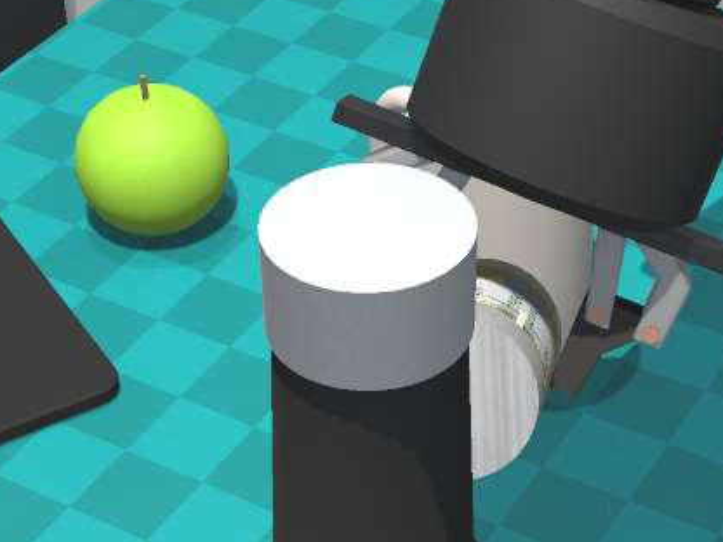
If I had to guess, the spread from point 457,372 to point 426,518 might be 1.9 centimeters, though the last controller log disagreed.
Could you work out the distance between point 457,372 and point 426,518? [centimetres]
2.4
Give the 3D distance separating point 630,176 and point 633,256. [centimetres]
28.2
